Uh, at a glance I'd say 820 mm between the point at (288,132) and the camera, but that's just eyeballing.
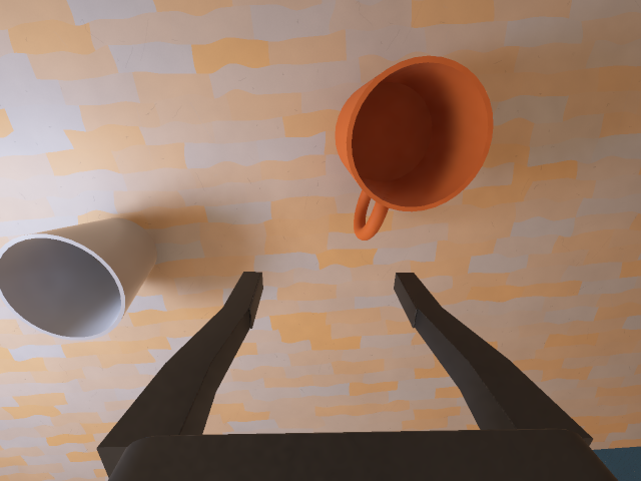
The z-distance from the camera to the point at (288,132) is 247 mm.
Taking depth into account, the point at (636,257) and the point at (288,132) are 374 mm apart.
